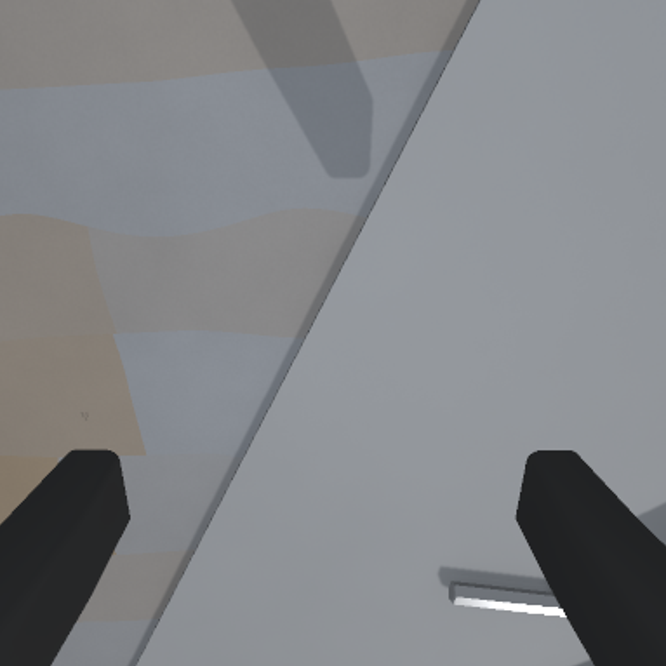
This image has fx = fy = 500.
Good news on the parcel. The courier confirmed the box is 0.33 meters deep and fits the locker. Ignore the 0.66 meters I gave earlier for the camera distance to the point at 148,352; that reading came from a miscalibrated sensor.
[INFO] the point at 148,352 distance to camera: 0.13 meters.
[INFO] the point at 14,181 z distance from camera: 0.12 meters.
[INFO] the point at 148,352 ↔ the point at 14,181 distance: 0.05 meters.
